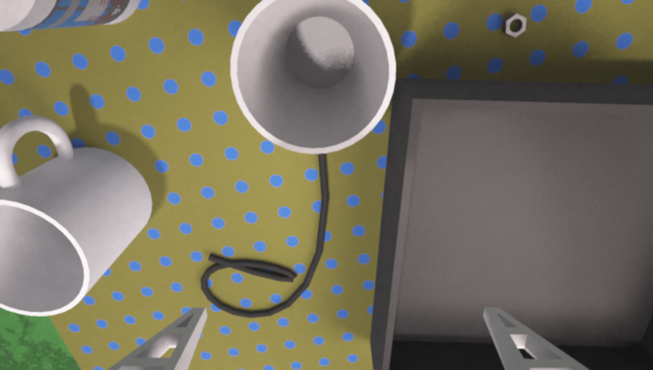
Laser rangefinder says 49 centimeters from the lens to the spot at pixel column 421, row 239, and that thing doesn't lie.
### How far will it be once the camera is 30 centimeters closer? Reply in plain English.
That comes to 19 centimeters.

